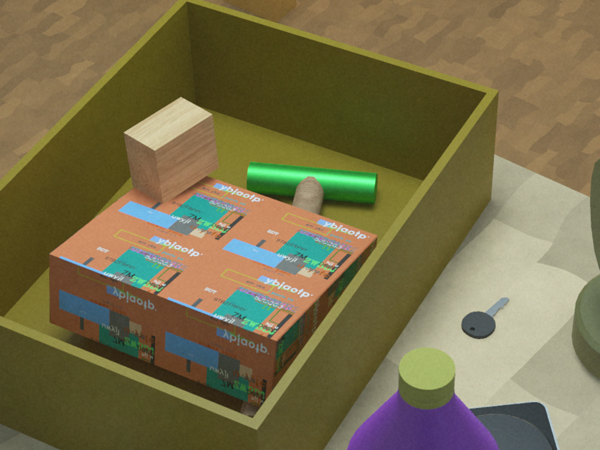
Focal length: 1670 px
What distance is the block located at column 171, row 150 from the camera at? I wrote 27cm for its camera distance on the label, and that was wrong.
130.8cm

